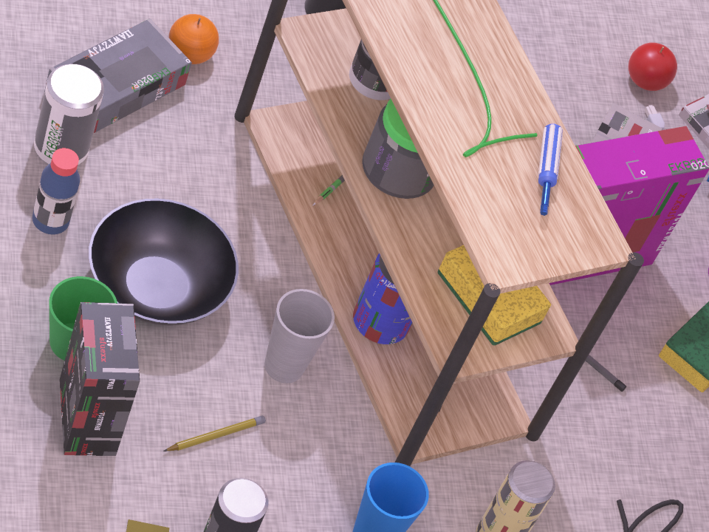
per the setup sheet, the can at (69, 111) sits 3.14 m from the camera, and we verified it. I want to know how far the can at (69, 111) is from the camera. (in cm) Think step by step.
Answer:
Distance from the camera = 314.0 cm, as given
No estimate is needed, so the answer is 314.0 cm.
